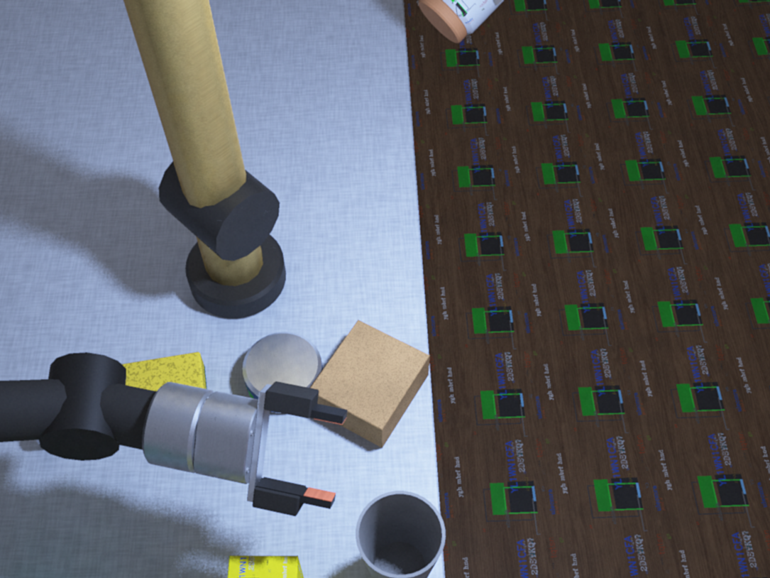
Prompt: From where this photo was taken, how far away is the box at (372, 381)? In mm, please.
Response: Approximately 980 mm.

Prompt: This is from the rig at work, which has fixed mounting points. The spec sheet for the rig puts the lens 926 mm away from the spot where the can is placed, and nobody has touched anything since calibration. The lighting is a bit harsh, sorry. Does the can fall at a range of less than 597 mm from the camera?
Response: no

